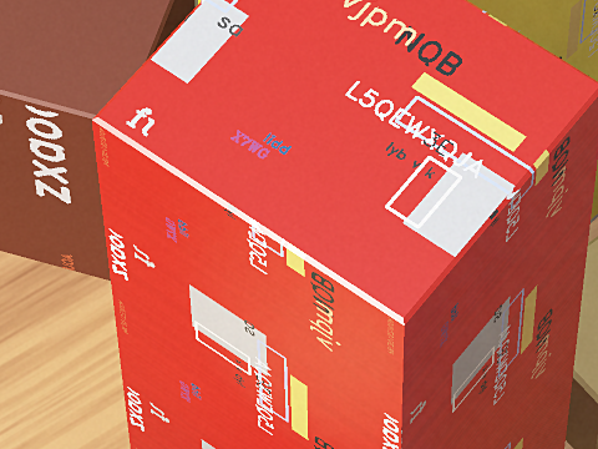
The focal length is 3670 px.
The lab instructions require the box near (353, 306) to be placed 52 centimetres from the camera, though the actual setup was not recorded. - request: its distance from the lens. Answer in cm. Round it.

66 centimetres

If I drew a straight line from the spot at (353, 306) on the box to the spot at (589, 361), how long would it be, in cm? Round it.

20 centimetres

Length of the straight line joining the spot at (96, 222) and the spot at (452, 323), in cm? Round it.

21 centimetres

